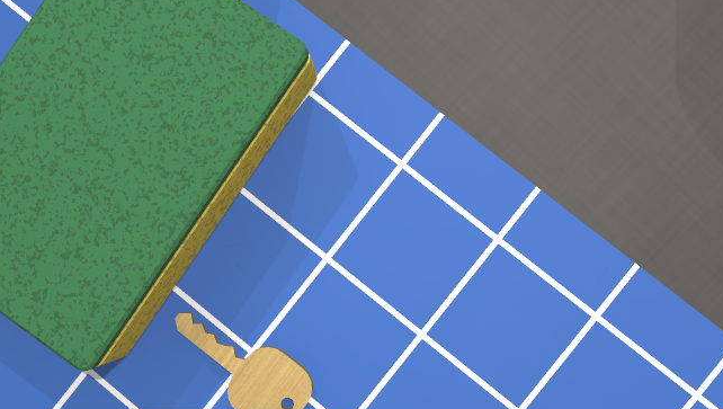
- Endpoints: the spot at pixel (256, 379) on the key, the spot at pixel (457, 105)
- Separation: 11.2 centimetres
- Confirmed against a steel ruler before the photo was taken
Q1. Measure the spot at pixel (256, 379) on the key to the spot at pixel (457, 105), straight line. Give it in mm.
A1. Straight line: 112 millimetres.

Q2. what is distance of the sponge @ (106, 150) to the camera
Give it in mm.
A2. The depth is 236 millimetres.

